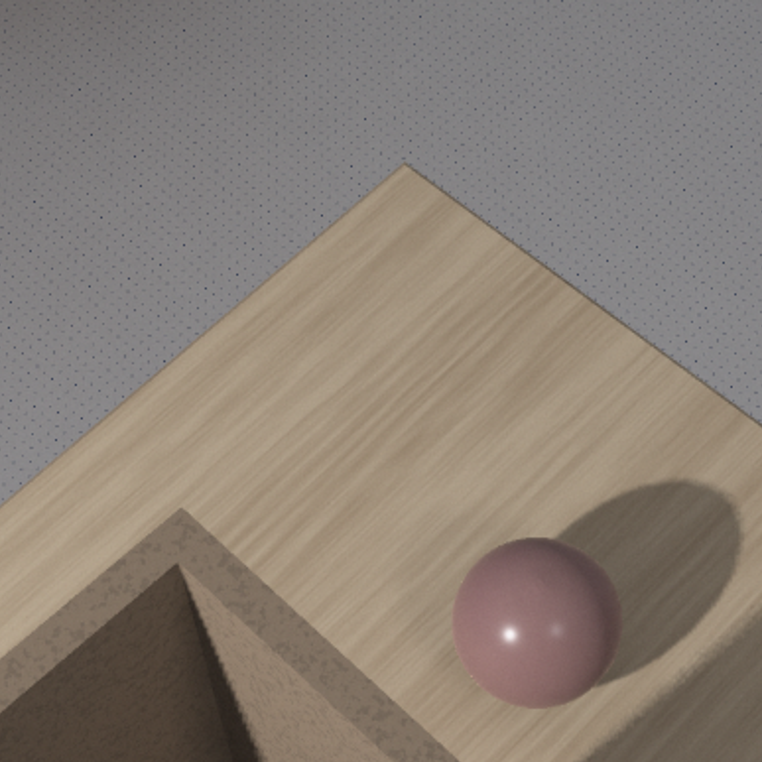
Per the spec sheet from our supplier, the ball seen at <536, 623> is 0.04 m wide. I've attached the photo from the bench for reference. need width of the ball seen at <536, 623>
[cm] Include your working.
Real size = 4.0 cm (your figure)
There's nothing to calculate: the width is 4.0 cm.
